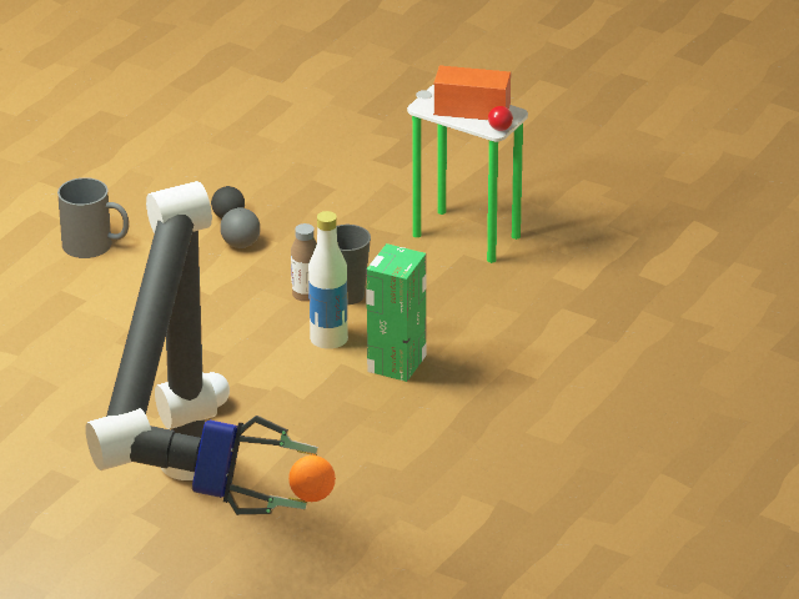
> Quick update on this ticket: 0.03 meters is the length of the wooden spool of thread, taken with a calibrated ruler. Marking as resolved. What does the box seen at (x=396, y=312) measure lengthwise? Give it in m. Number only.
0.21
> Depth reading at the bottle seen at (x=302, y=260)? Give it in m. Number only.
4.92
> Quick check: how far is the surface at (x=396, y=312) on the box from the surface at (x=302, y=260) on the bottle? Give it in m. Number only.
0.26
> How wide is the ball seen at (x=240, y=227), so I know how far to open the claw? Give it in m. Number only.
0.07
